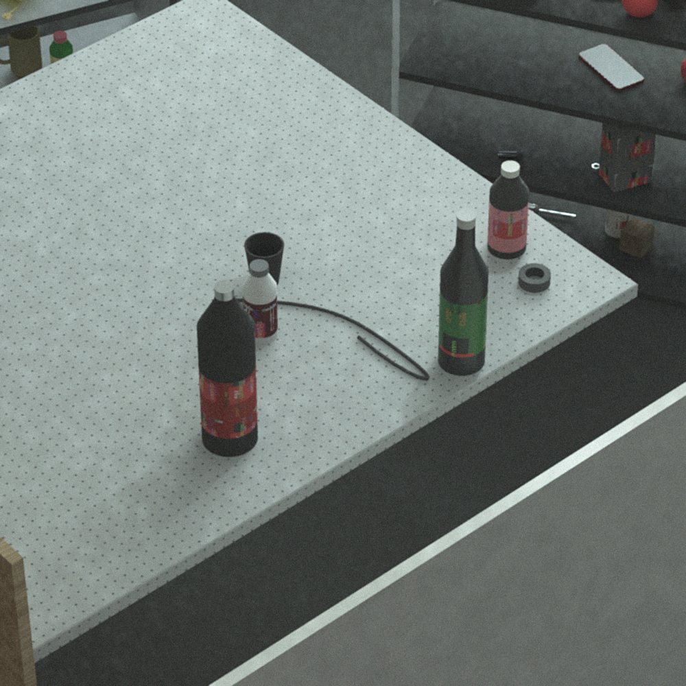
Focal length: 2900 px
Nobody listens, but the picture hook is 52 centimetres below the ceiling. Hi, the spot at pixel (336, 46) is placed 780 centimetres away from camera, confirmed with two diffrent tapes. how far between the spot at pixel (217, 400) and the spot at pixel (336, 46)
271 centimetres.
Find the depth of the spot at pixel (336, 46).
780 centimetres.
